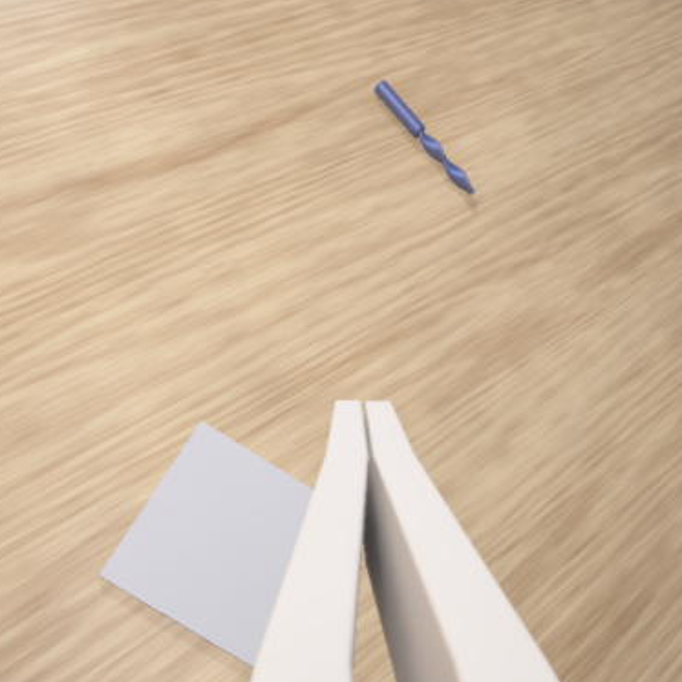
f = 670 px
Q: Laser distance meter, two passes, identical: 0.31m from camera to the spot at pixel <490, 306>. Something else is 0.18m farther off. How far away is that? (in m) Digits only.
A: 0.49
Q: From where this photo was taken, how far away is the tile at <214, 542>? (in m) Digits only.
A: 0.224
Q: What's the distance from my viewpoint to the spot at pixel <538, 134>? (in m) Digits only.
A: 0.369
